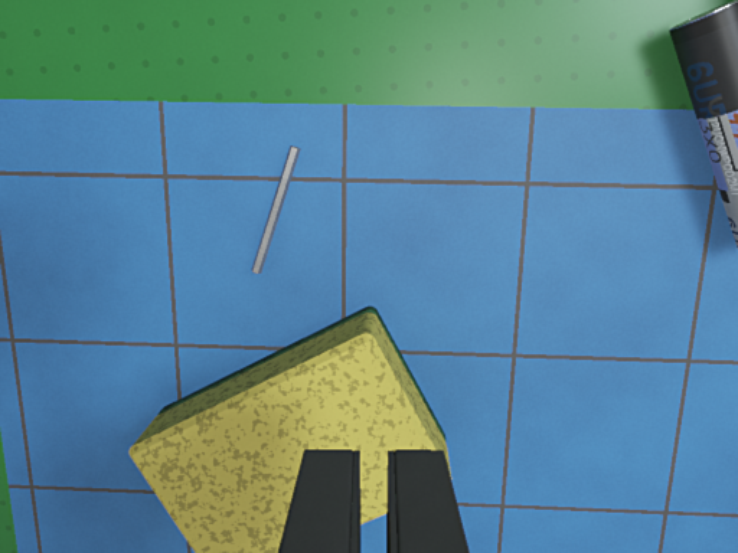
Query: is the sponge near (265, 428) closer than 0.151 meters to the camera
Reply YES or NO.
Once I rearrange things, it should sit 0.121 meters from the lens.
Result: NO
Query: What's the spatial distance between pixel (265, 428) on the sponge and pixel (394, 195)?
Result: 0.083 meters
